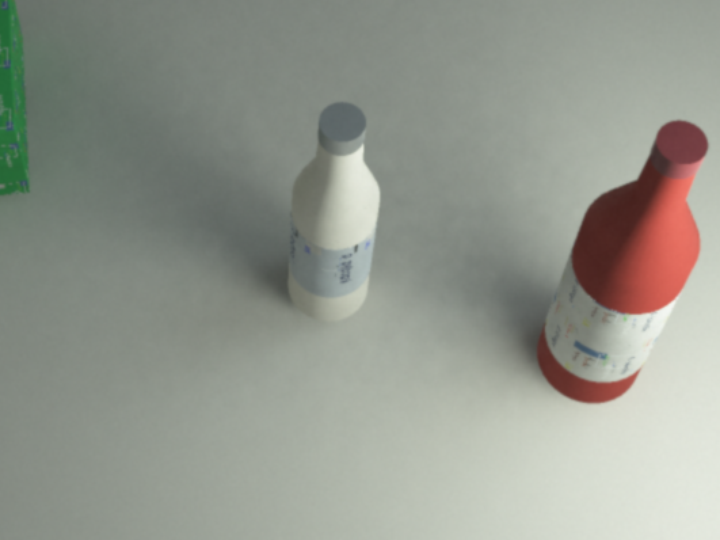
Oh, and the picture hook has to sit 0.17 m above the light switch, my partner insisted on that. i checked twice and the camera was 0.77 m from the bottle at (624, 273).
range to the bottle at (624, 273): 0.77 m
